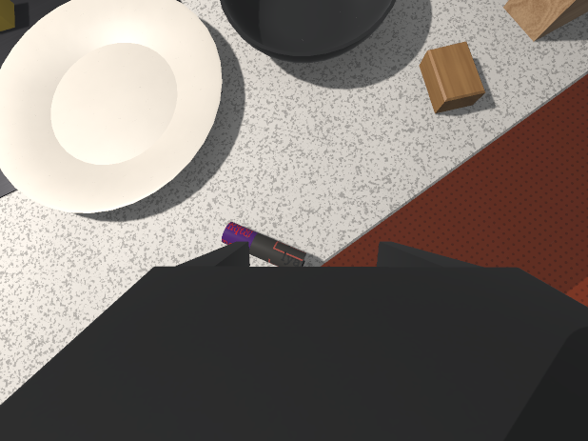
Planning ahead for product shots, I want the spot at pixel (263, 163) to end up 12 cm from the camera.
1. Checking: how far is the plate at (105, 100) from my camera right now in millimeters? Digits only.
238
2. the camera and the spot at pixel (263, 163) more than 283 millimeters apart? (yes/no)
No.
